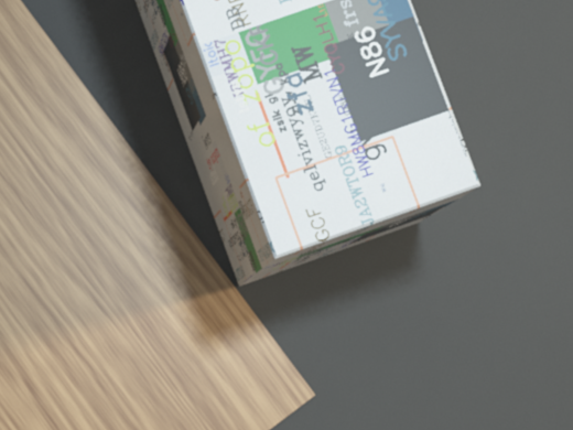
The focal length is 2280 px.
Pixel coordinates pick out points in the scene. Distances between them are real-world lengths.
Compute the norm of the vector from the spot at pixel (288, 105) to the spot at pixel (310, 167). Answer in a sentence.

A straight line from the spot at pixel (288, 105) to the spot at pixel (310, 167) would be 1.9 centimeters long.

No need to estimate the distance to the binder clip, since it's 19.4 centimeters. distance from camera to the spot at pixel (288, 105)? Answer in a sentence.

The spot at pixel (288, 105) sits 66.4 centimeters from the camera.

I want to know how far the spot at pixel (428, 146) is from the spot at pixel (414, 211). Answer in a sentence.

In the real scene, the spot at pixel (428, 146) and the spot at pixel (414, 211) are separated by 2.1 centimeters, point to point.

